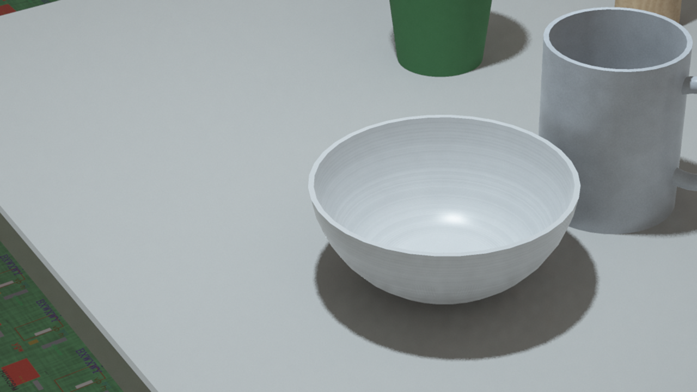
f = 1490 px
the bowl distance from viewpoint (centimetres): 86.9
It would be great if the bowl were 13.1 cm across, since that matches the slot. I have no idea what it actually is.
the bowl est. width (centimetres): 13.6
